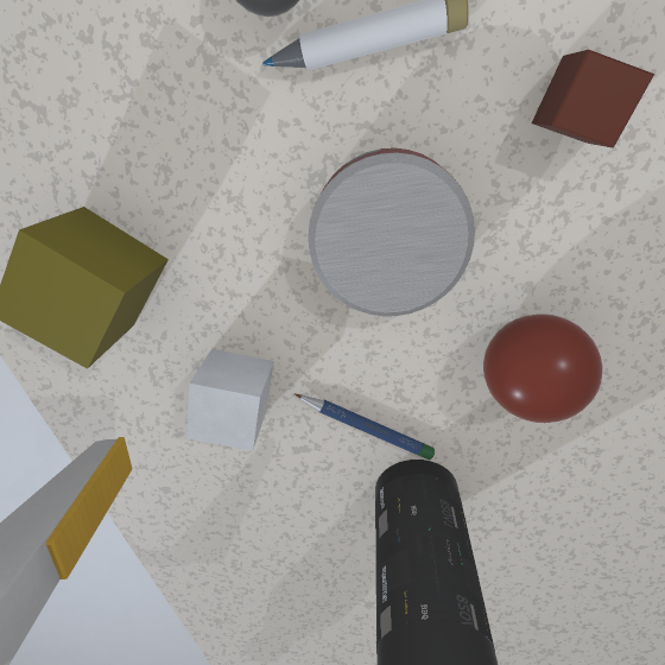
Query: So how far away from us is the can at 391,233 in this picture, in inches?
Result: 9 inches.
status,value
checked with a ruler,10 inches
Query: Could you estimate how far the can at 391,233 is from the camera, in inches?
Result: 10 inches.
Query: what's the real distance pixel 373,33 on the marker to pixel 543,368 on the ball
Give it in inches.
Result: 7.9 inches.
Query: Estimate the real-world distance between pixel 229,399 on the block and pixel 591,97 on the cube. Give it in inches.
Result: 10.4 inches.
